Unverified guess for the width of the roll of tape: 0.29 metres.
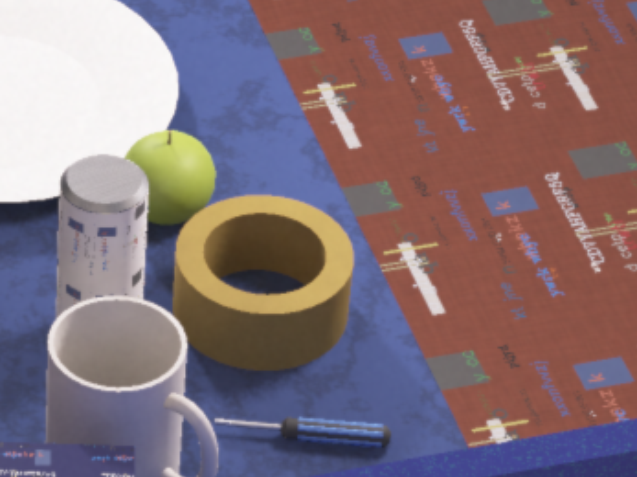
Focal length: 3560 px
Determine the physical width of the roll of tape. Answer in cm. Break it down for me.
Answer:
Depth ≈ 218.7 cm
Edges: (175, 274), (349, 291)
Size in pixels = √((349 - 175)² + (291 - 274)²) = 175 px
Actual size = depth · size in pixels / focal length = 218.7 · 175 / 3560 = 10.8 cm
